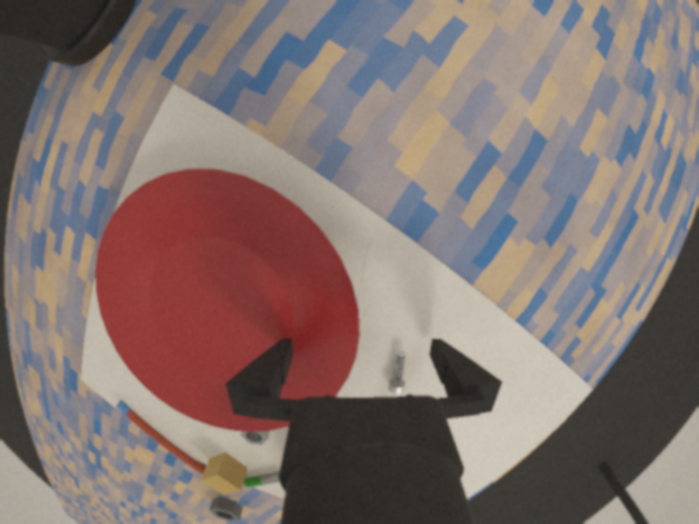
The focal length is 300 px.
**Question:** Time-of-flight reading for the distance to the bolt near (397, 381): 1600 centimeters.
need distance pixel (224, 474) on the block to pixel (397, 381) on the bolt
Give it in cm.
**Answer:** About 17.1 centimeters.

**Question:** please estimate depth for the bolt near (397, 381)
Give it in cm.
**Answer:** It looks closer to 18.1 centimeters, so I'd double-check that 1600 centimeters.

